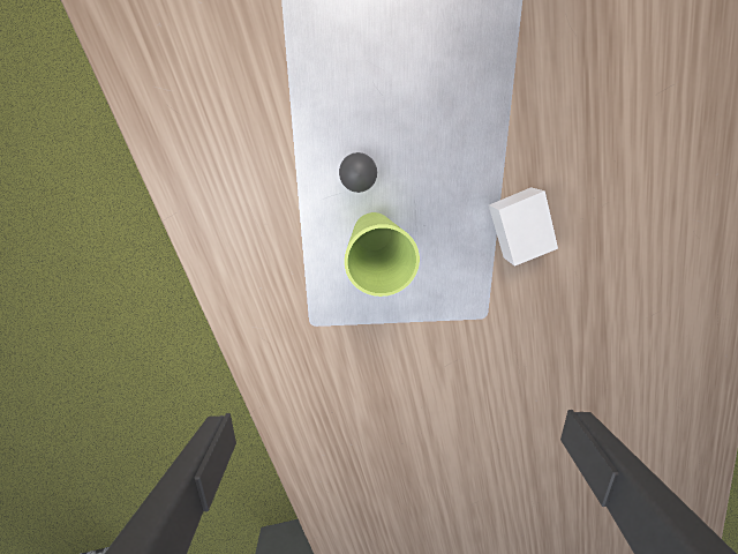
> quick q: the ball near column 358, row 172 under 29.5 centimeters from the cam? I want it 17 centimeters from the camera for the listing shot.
Nope.
